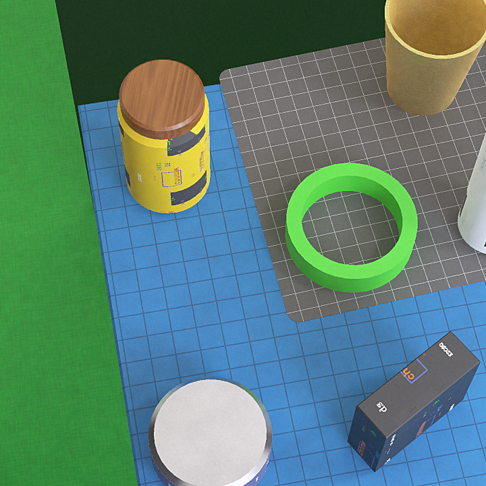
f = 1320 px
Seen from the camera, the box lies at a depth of 873 mm.
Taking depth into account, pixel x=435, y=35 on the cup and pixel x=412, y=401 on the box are 330 mm apart.
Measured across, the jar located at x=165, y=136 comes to 62 mm.
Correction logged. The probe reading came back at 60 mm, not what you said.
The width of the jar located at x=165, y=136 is 60 mm.
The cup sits 1018 mm from the camera.
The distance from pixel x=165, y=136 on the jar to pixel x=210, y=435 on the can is 200 mm.
